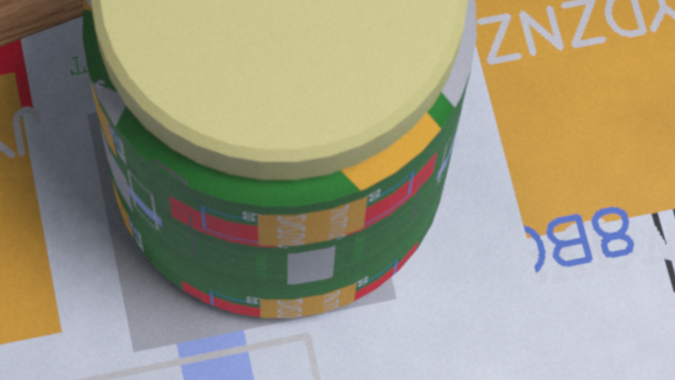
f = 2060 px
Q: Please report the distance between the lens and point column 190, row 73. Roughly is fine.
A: 43 centimetres
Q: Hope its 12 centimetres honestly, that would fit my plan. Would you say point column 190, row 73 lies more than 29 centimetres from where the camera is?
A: yes
